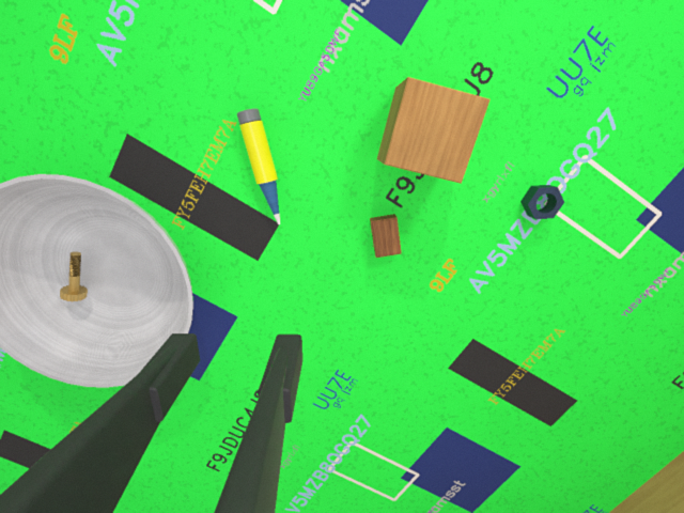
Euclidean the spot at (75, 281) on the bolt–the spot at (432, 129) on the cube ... 31.2 centimetres
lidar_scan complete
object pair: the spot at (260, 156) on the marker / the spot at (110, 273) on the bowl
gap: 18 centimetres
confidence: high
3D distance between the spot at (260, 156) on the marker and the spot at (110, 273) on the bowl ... 18 centimetres
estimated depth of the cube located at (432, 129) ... 24 centimetres
